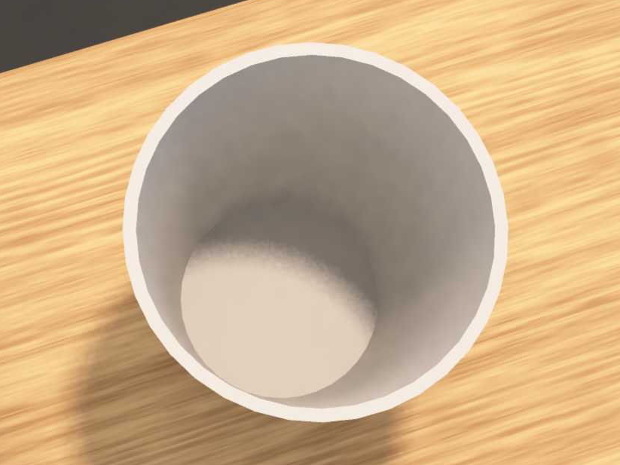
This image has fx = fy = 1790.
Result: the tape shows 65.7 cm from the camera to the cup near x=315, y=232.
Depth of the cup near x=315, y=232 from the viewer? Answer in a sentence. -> The distance from the camera to the cup near x=315, y=232 is 65.7 cm.
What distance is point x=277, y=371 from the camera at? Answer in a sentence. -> In camera coordinates, point x=277, y=371 has a depth of 64.5 cm.
